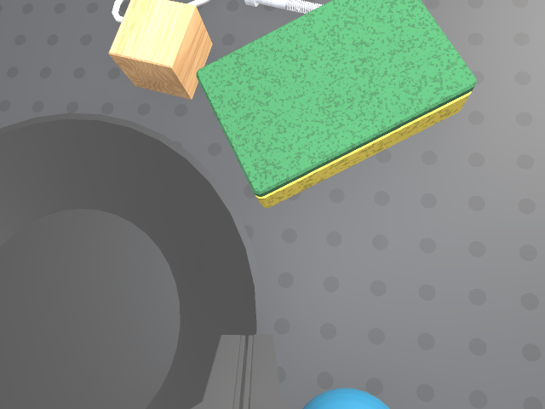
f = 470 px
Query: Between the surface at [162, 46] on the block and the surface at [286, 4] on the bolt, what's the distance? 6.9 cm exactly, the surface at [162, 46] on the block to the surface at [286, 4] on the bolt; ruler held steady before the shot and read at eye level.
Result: 6.9 cm.
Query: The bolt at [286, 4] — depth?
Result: 23.7 cm.
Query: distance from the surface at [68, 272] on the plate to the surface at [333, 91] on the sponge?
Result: 14.6 cm.
